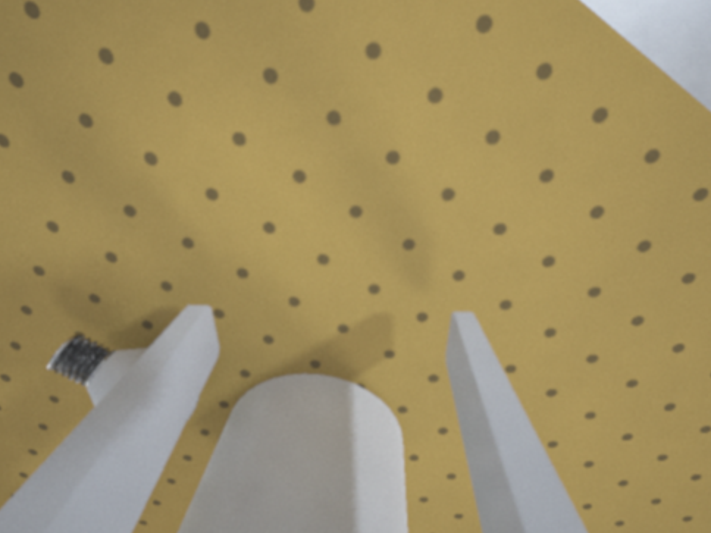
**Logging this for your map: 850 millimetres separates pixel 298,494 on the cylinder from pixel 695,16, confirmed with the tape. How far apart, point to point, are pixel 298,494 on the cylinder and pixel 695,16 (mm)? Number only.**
850

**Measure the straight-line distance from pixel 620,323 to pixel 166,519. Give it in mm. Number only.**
197

